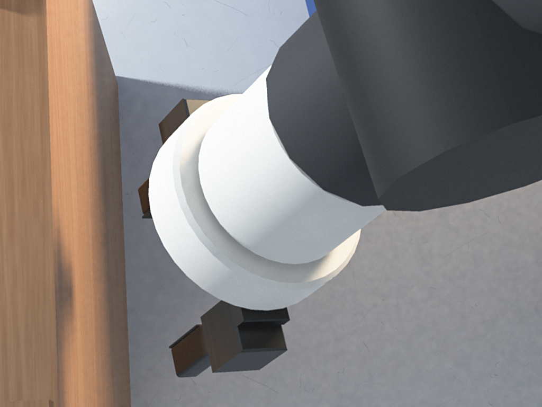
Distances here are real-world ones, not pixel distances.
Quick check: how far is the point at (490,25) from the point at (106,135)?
0.465 m
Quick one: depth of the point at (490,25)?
0.432 m
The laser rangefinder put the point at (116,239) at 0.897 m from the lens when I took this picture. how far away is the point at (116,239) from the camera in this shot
0.897 m
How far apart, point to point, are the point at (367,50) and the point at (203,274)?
0.143 m
